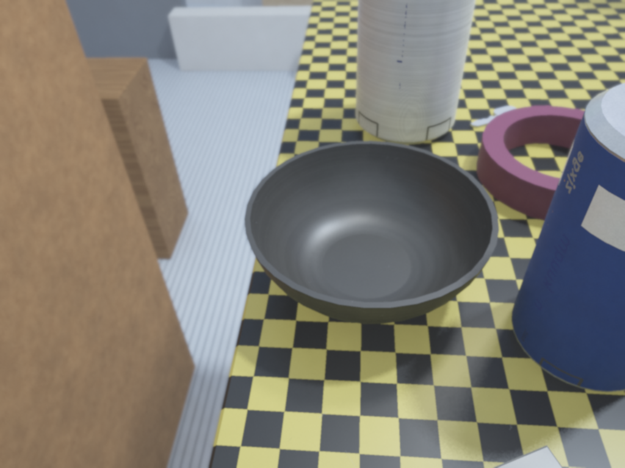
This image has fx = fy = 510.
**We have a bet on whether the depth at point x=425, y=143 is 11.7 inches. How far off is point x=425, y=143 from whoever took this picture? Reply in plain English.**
The scene depth at point x=425, y=143 is 15 inches.

